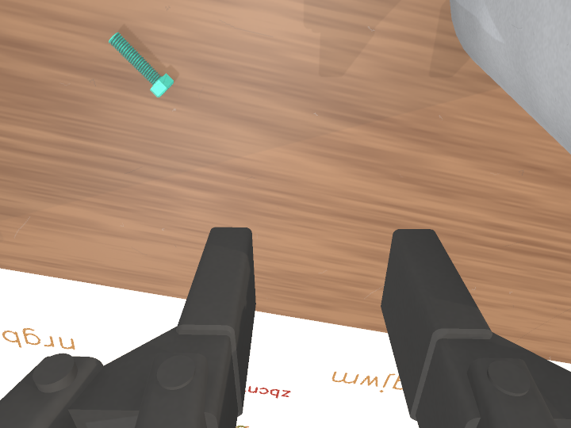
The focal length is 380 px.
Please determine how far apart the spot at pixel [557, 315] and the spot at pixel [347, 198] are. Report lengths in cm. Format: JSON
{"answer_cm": 12.9}
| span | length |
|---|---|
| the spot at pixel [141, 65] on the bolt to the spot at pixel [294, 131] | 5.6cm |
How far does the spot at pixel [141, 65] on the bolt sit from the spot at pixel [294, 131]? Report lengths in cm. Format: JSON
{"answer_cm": 5.6}
